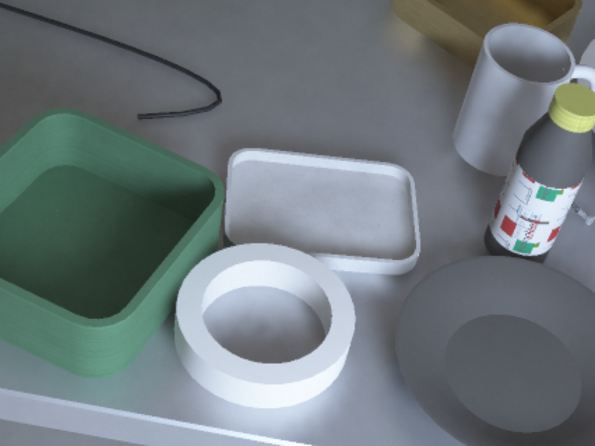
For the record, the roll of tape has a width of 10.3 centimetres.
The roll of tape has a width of 10.3 centimetres.
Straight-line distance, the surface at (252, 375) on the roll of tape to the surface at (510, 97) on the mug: 27 centimetres.
